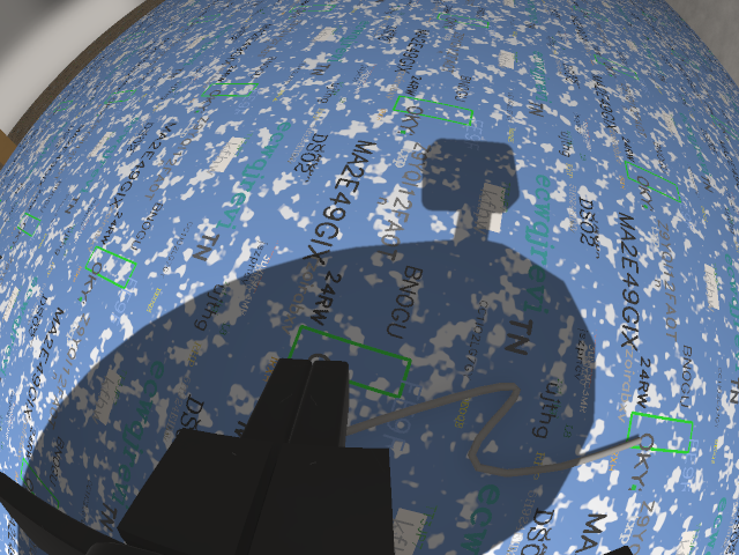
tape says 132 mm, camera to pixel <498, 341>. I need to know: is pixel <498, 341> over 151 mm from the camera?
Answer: no
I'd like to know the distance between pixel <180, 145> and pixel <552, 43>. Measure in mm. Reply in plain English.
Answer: Pixel <180, 145> and pixel <552, 43> are 326 mm apart.
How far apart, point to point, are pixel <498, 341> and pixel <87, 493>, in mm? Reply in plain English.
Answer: A straight line from pixel <498, 341> to pixel <87, 493> would be 223 mm long.
